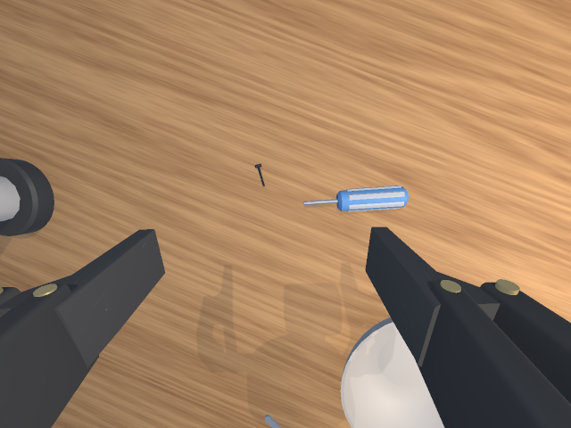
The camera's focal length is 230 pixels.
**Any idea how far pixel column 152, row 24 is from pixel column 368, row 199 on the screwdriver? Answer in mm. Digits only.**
287

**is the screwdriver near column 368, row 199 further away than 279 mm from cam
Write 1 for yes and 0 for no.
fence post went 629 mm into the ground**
0

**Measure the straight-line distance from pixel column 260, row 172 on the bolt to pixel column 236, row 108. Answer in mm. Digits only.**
72

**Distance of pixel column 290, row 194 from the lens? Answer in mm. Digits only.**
251

